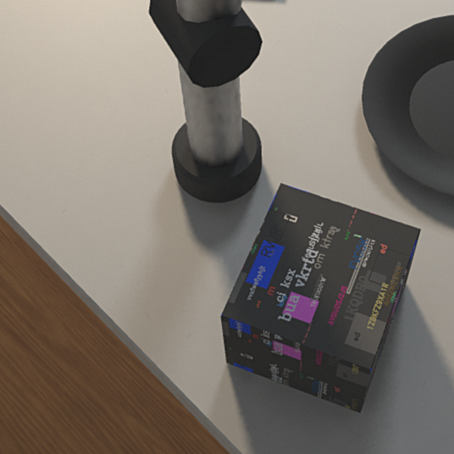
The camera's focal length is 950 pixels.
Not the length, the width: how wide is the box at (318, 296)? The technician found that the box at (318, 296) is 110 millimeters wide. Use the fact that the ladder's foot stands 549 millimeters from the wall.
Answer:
110 millimeters
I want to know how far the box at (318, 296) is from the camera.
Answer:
660 millimeters
